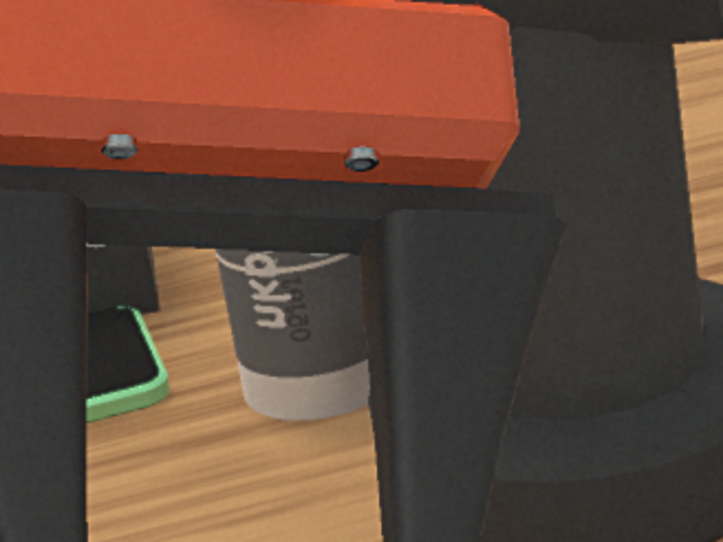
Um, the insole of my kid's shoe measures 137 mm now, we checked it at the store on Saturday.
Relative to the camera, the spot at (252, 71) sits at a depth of 322 mm.
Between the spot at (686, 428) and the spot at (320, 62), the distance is 307 mm.
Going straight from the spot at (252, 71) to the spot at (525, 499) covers 305 mm.
